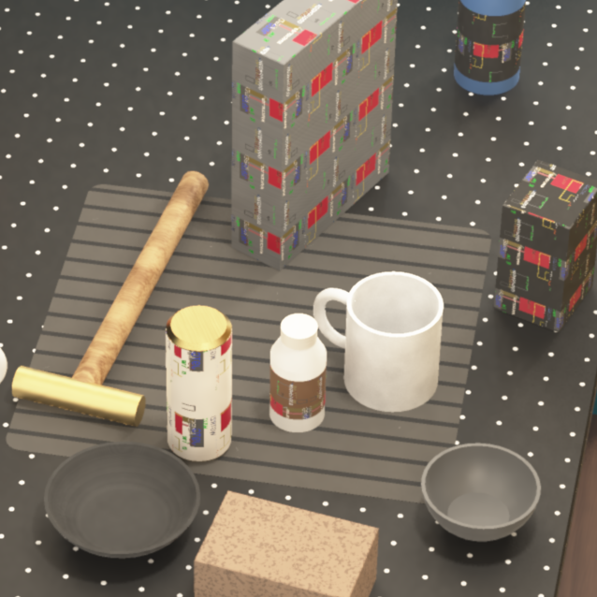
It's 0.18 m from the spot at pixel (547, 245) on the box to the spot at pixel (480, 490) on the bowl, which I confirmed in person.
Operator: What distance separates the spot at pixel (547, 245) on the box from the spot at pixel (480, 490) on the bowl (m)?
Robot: 0.18 m
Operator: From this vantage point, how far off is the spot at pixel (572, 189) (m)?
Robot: 1.98 m
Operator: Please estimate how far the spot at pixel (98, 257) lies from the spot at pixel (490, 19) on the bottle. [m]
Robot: 0.34 m
